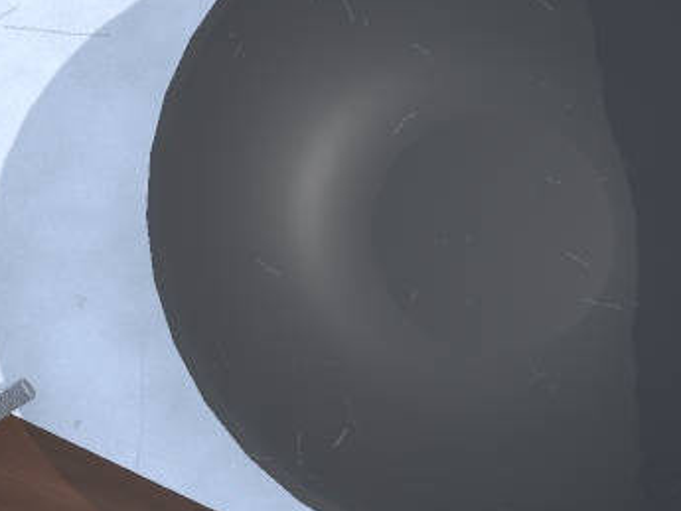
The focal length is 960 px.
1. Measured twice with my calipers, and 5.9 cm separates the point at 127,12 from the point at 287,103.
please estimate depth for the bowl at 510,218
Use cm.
25.4 cm.
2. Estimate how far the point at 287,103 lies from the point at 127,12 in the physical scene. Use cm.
5.9 cm.
